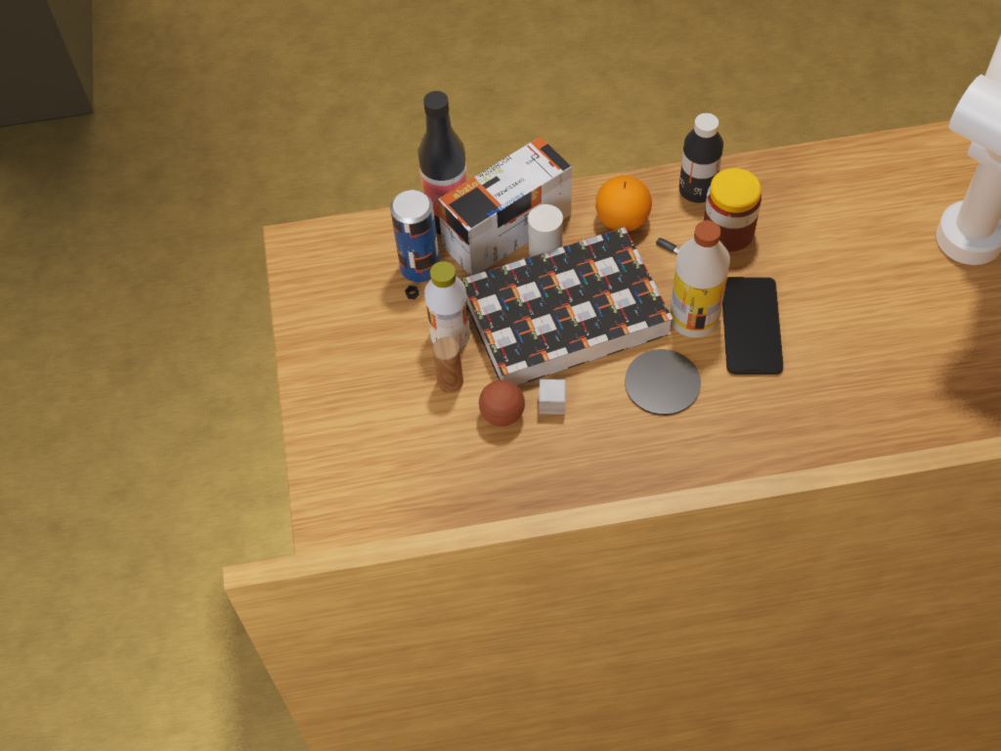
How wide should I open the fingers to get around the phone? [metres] Probably around 0.07 metres.
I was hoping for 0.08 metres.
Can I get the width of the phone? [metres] Close to 0.07 metres.
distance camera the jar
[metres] Around 1.72 metres.
